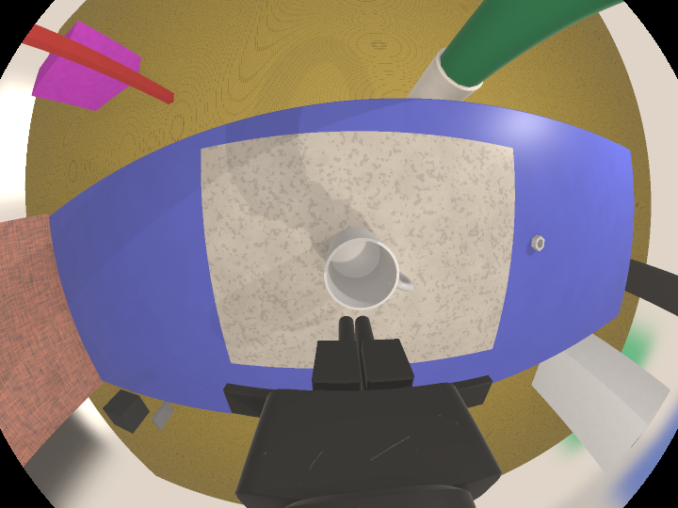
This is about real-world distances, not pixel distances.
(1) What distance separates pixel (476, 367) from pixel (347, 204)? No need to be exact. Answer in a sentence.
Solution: I'd say 42 cm.
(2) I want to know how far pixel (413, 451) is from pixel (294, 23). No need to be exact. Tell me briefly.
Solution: Roughly 177 cm.
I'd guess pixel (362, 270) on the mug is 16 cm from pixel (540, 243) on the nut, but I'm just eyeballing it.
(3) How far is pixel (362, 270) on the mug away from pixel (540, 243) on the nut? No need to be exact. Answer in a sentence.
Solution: That's roughly 35 cm.
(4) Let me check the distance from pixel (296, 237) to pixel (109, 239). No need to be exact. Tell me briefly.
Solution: Roughly 43 cm.
